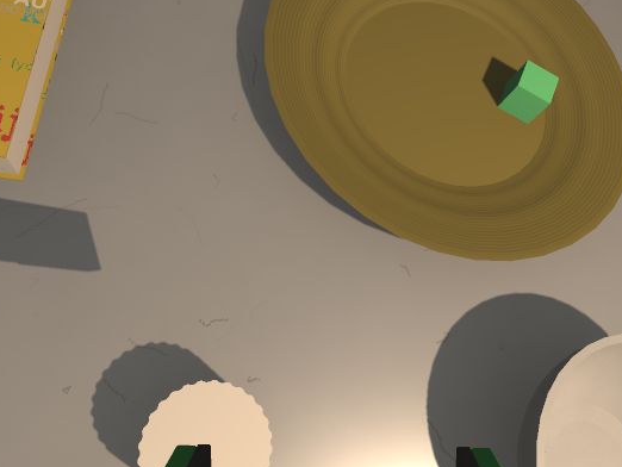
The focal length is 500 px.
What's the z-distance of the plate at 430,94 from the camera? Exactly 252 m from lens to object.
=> That 252 m doesn't fit this picture. I'd estimate 252 mm.
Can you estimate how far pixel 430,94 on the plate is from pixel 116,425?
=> 202 mm.
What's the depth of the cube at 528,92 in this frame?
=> 242 mm.
